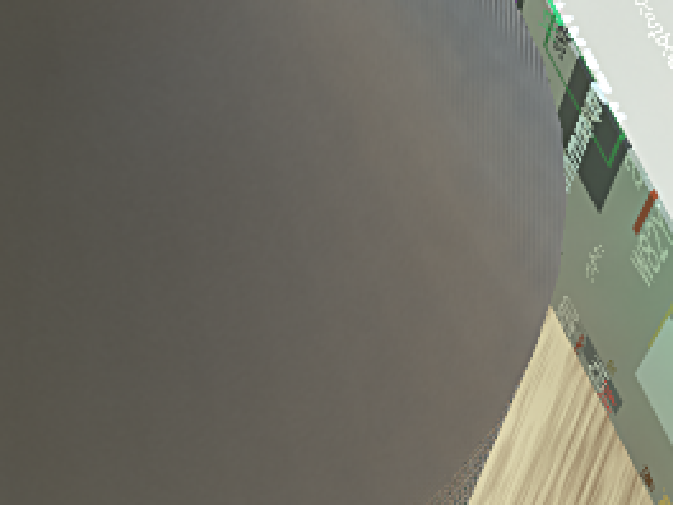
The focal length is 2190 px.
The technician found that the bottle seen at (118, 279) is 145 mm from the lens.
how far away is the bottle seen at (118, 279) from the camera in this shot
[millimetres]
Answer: 145 mm
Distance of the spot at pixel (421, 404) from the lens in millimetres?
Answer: 166 mm
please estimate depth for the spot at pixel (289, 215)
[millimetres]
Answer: 147 mm
